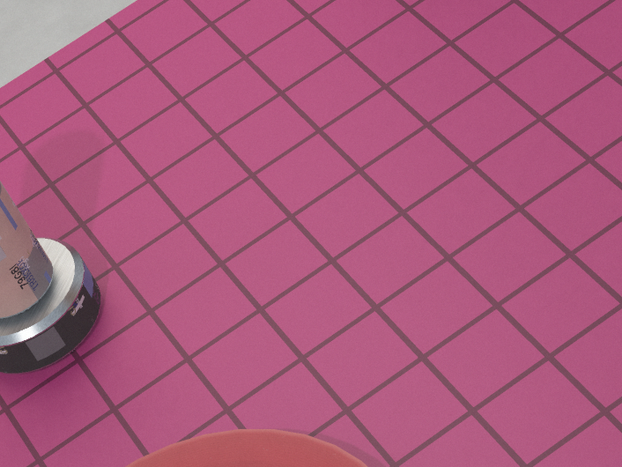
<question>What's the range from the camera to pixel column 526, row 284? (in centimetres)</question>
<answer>110.3cm</answer>
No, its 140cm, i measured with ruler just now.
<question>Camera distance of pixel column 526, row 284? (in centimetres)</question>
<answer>140cm</answer>
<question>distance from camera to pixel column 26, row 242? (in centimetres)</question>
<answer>145.8cm</answer>
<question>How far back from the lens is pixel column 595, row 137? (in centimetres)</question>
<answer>147.6cm</answer>
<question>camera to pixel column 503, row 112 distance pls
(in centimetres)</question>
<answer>152.7cm</answer>
